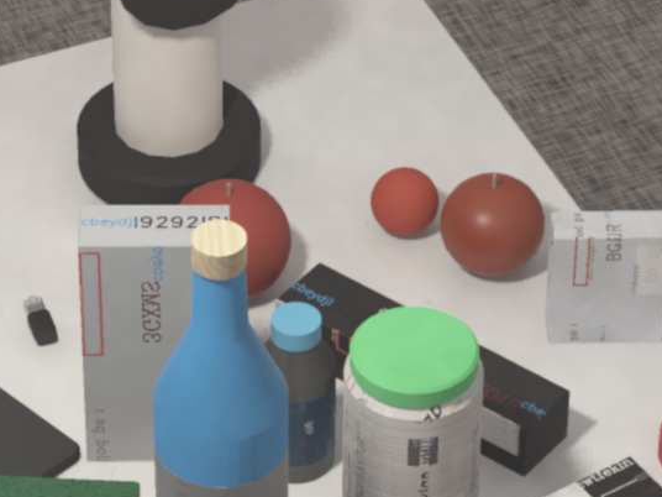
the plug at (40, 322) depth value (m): 2.59
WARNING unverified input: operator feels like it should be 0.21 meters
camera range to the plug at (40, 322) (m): 2.59
